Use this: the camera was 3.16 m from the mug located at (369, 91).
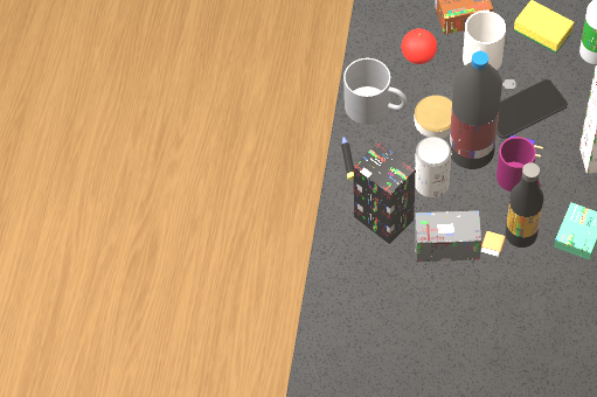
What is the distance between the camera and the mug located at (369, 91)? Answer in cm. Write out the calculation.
Depth: about 316.0 cm, as given
Answer: 316.0 cm
